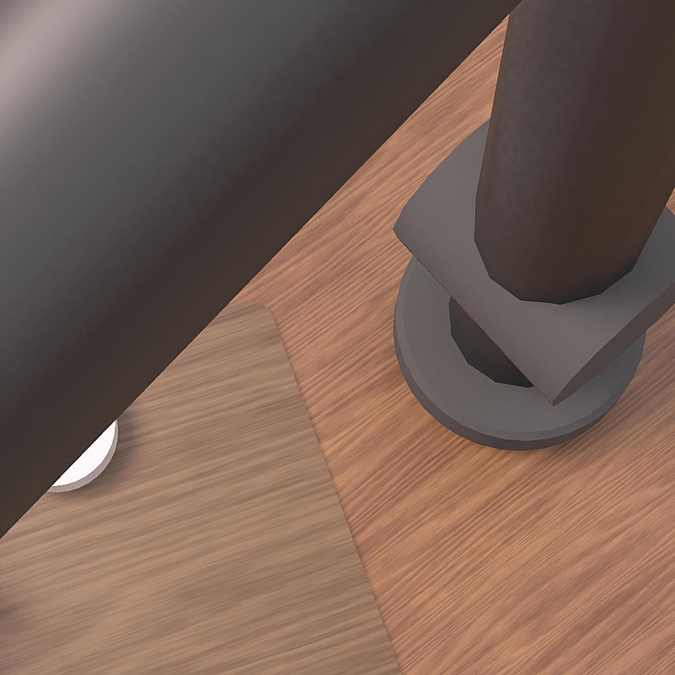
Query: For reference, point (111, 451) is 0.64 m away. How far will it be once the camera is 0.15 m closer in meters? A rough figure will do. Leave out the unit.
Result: 0.49
